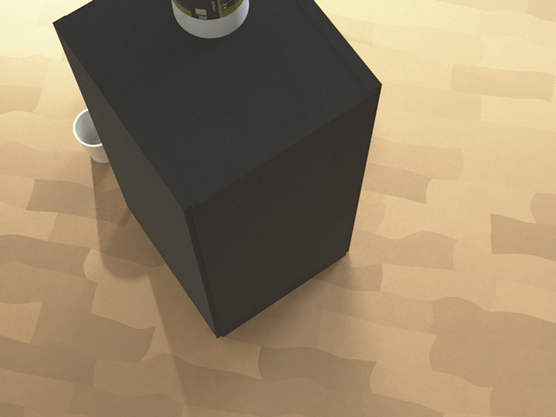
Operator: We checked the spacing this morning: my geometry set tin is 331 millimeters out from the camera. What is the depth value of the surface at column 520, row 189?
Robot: 1748 millimeters
